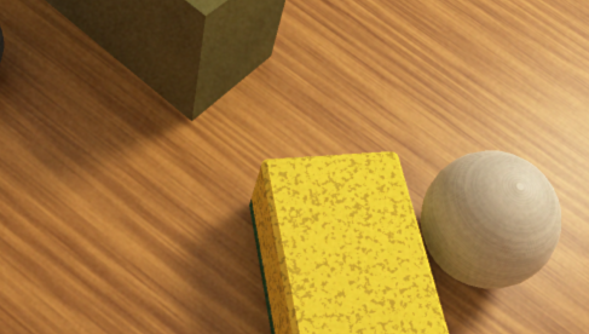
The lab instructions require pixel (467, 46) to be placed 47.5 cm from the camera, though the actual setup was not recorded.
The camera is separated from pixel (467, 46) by 38.9 cm.
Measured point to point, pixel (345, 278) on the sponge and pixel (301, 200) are 3.4 cm apart.
